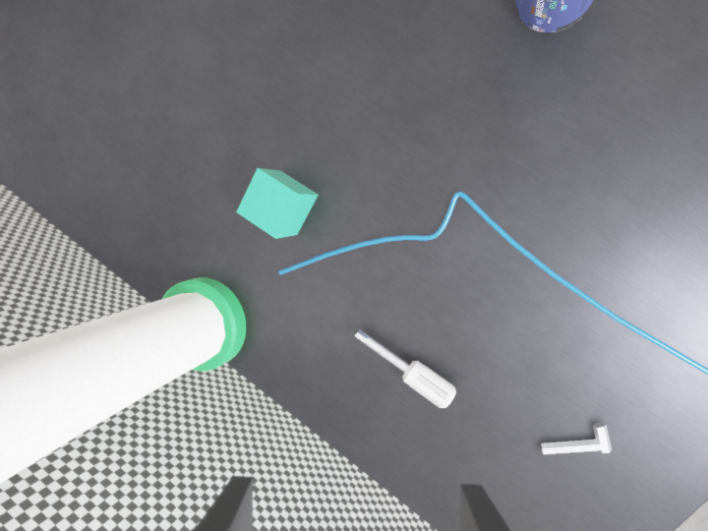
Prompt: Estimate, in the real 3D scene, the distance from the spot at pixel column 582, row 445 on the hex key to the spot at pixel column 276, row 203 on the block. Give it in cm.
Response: 30.7 cm

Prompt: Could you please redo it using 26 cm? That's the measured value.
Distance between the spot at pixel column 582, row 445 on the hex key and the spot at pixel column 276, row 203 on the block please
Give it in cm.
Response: 26 cm

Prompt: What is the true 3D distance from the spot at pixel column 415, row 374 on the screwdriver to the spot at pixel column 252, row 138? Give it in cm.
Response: 21.4 cm

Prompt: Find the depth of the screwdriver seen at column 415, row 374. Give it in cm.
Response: 32 cm

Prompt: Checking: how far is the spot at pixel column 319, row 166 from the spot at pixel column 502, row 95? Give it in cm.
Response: 13.4 cm

